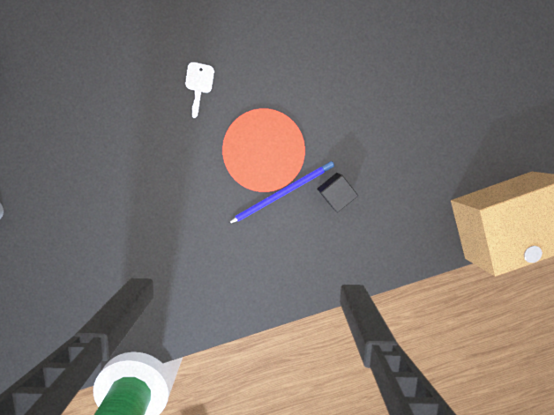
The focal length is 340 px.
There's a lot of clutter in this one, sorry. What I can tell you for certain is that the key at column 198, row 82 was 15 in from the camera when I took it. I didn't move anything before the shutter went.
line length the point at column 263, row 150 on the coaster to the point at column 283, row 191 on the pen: 2 in.
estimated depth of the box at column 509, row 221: 15 in.
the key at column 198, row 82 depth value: 15 in.
